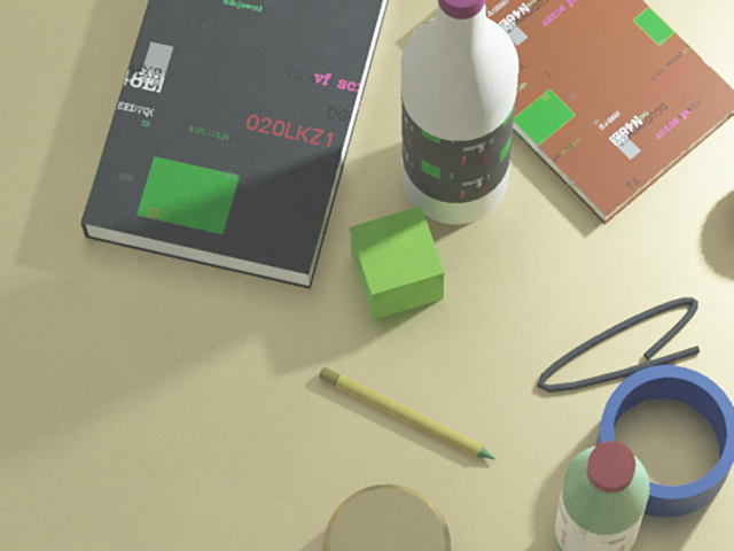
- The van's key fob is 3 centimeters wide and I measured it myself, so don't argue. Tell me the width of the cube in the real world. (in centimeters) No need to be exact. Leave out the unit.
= 6
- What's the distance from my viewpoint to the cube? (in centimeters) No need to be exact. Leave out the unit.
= 178
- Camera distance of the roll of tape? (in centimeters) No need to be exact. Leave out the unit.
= 177
